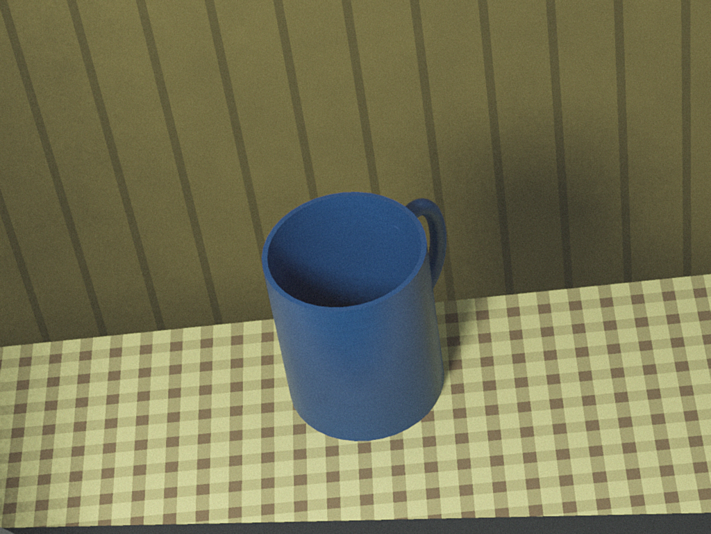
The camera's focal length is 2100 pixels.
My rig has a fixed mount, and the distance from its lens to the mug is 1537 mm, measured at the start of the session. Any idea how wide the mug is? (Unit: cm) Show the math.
Distance ≈ 153.7 cm (from the question)
Endpoints: (272, 315), (436, 318)
Apparent span = √((436 − 272)² + (318 − 315)²) = 164 px
True span = distance × apparent span ÷ focal length = 153.7 × 164 ÷ 2100 = 12.0 cm
